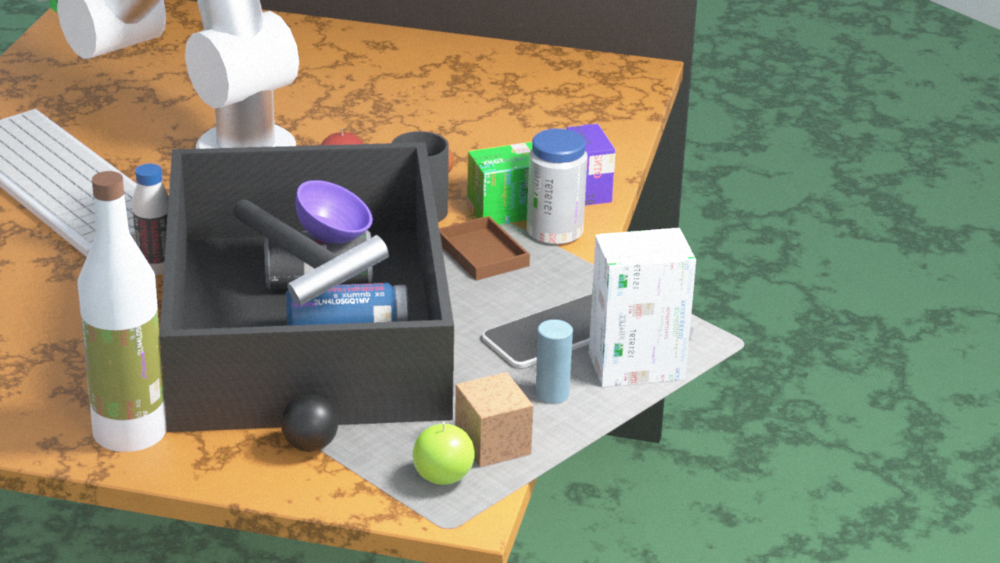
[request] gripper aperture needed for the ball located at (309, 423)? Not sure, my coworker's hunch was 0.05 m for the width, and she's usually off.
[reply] 0.06 m
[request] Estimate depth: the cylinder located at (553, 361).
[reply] 2.16 m
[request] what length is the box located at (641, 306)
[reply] 0.17 m
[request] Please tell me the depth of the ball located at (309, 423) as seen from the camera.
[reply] 2.07 m
